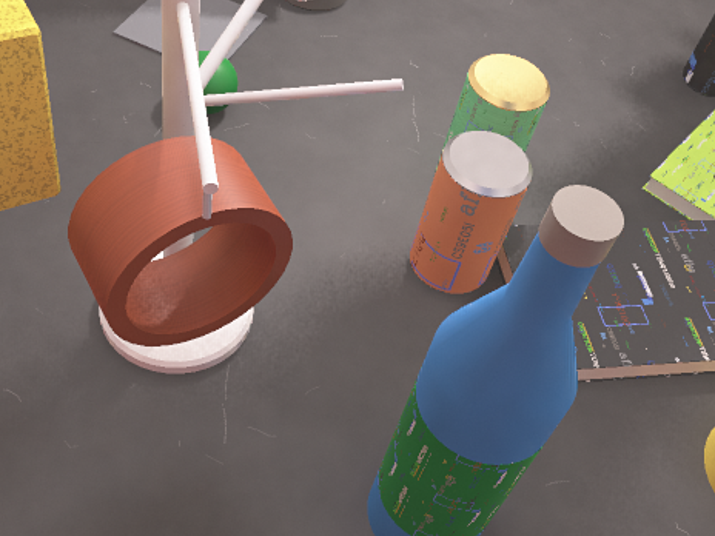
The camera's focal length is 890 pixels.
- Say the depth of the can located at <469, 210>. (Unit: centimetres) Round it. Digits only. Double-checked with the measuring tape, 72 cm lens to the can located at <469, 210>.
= 72
